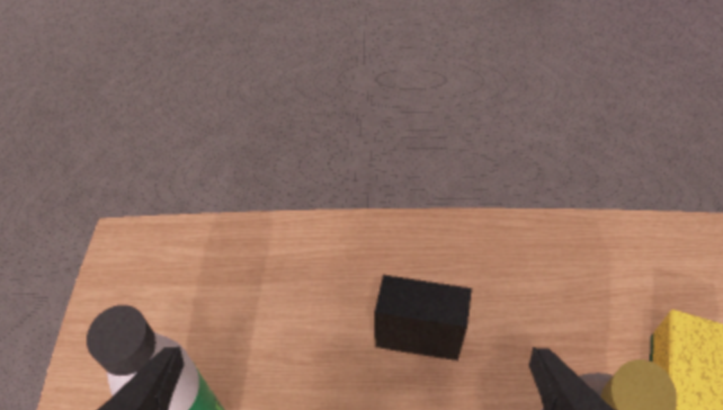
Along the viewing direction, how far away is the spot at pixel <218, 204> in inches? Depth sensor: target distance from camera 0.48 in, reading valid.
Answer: I think there's been a mix-up: it looks like 61 in, not 0.48 in.
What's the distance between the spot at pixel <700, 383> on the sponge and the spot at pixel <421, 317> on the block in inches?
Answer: roughly 8 in
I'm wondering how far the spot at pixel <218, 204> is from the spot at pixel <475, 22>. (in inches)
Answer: roughly 57 in
